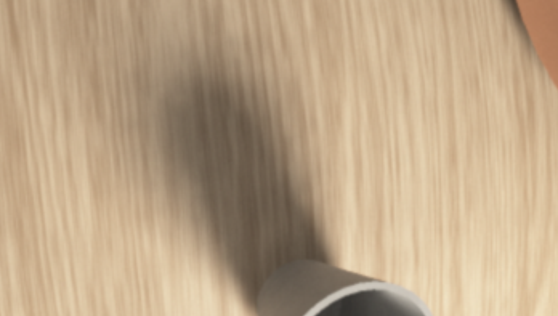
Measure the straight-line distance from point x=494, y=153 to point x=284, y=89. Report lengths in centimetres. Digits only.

14.3

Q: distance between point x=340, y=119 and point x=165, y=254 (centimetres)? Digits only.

11.9

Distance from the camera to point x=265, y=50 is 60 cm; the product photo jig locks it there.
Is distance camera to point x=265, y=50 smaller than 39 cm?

no

